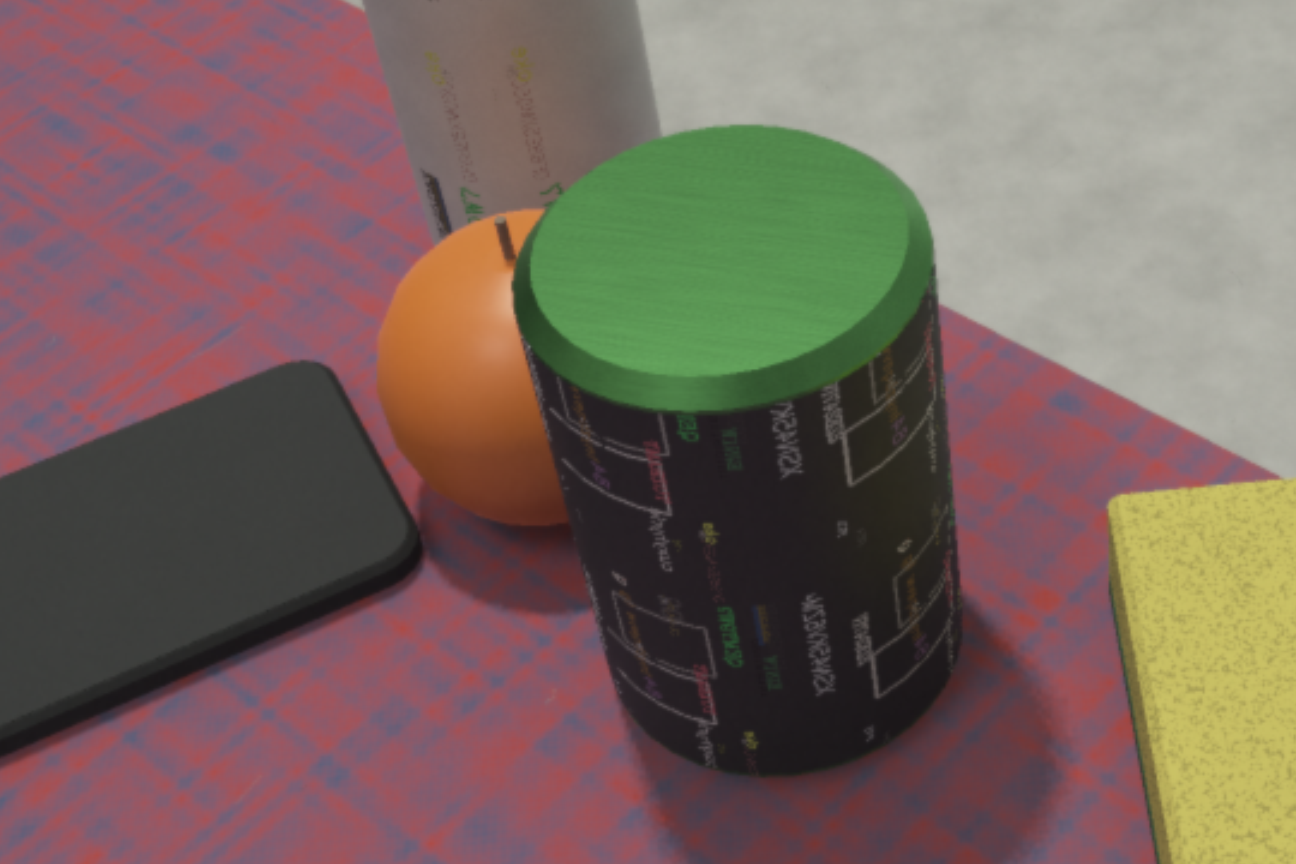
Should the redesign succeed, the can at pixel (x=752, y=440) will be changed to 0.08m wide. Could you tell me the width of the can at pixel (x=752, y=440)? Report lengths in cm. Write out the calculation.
Distance from the camera ≈ 39.0 cm
Edges: (558, 472), (947, 429)
Size in pixels = √((947 - 558)² + (472 - 429)²) = 391 px
Focal length ≈ 2190 px
True size = distance from the camera · size in pixels / focal length = 39.0 · 391 / 2190 = 7.0 cm
